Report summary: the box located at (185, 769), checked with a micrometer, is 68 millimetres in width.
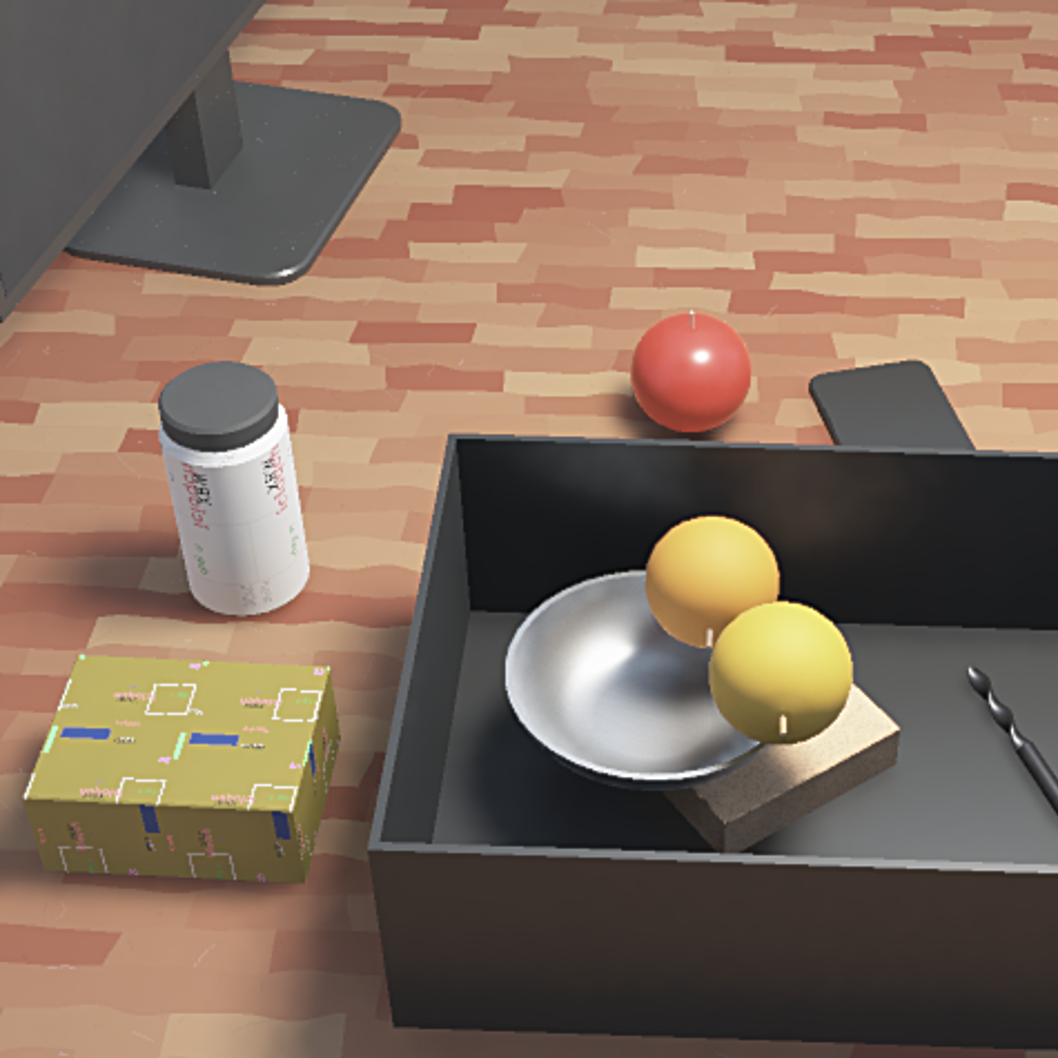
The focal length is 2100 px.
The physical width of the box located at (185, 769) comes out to 68 millimetres.
